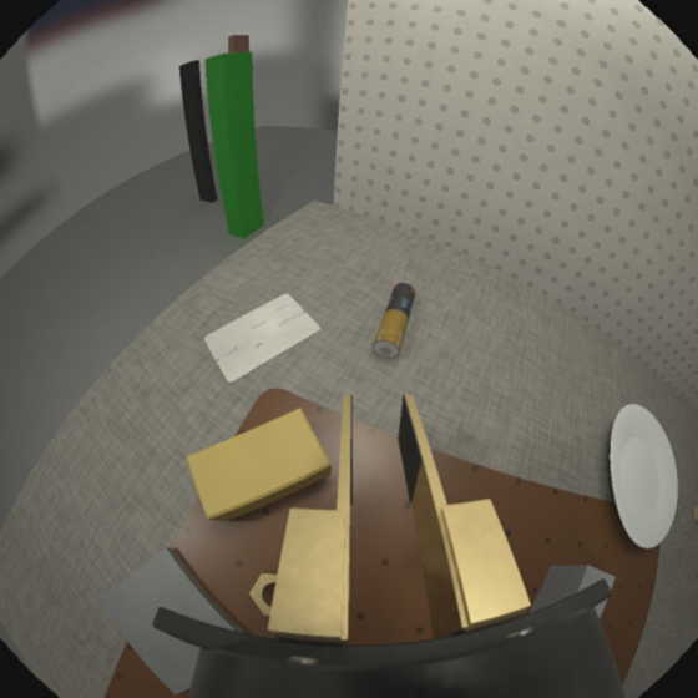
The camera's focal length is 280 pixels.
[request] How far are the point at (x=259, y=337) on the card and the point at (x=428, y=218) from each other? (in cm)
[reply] Approximately 31.4cm.
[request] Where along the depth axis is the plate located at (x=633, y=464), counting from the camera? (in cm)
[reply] Approximately 15.6cm.
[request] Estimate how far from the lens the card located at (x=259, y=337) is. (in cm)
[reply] Approximately 22cm.
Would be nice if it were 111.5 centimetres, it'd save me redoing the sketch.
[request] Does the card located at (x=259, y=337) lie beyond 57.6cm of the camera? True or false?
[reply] False.
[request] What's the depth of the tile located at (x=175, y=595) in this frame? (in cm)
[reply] Approximately 9.6cm.
